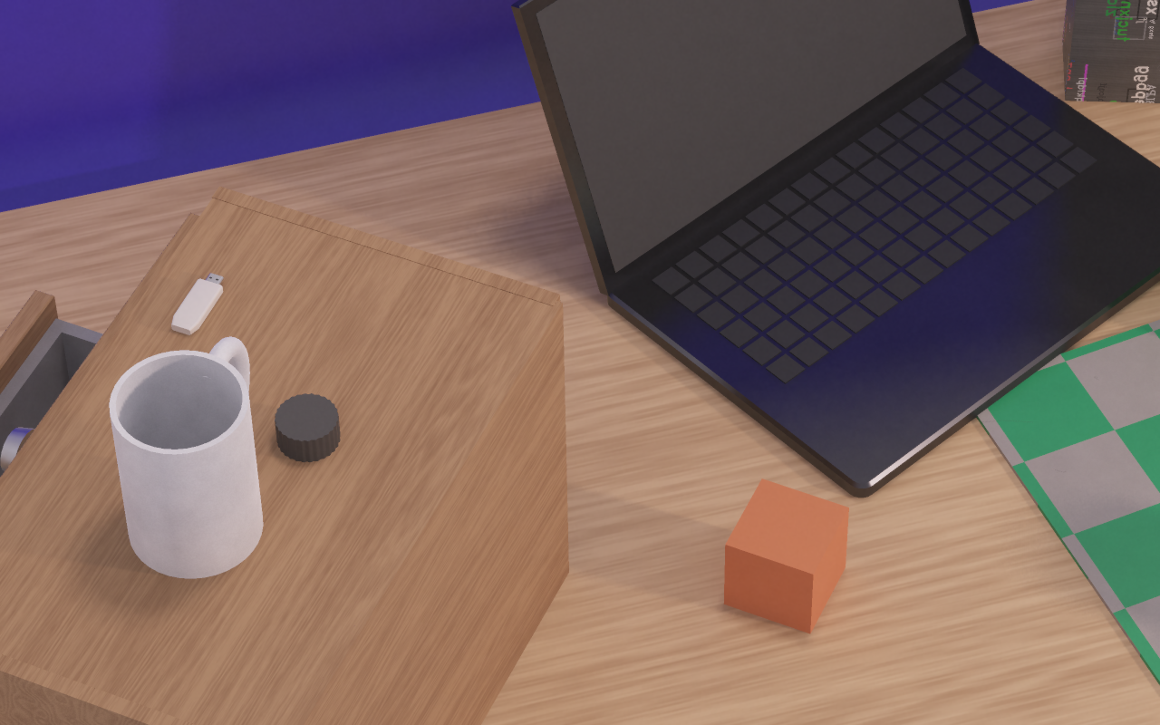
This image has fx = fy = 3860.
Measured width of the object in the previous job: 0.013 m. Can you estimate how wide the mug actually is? ~0.06 m.
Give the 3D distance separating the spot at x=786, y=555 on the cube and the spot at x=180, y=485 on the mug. ~0.4 m.
